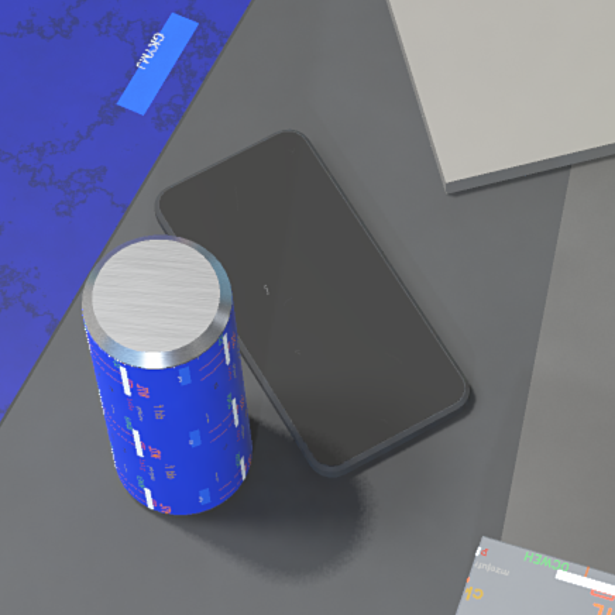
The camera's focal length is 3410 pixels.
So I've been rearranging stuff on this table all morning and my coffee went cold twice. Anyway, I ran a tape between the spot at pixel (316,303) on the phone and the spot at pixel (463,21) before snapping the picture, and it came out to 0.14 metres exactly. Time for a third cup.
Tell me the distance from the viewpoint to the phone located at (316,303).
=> 1.32 metres
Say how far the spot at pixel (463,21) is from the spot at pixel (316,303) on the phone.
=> 0.14 metres
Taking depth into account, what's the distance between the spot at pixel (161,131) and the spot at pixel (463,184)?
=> 1.03 metres
